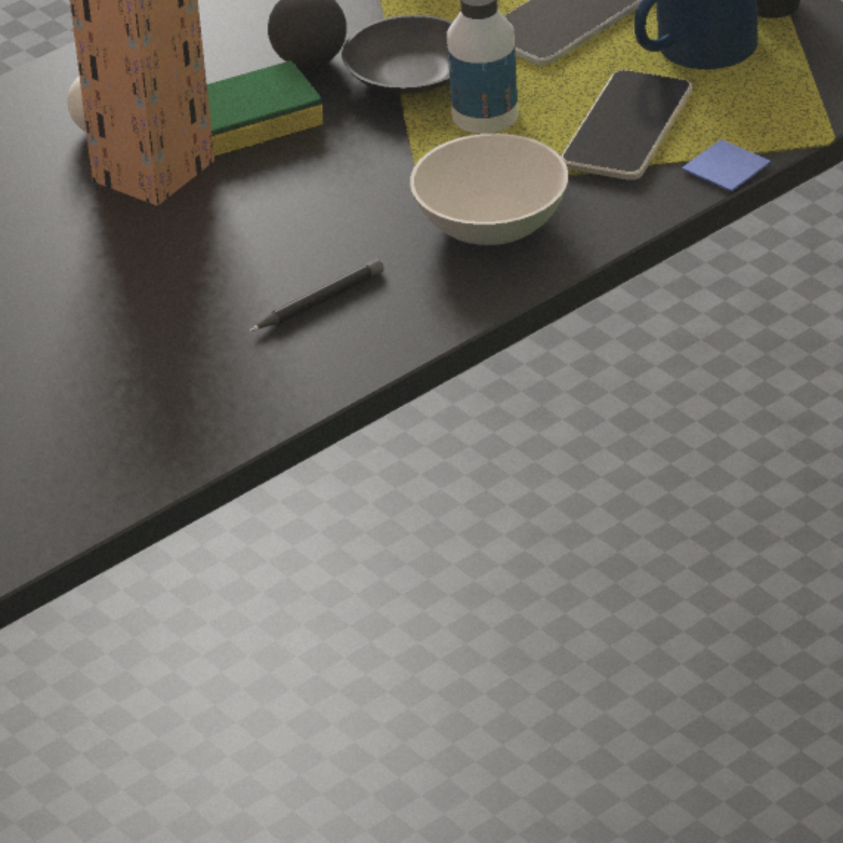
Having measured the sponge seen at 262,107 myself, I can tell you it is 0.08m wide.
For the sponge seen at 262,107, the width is 0.08m.
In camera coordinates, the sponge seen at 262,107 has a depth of 2.75m.
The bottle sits 2.72m from the camera.
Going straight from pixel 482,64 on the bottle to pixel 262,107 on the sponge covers 0.16m.
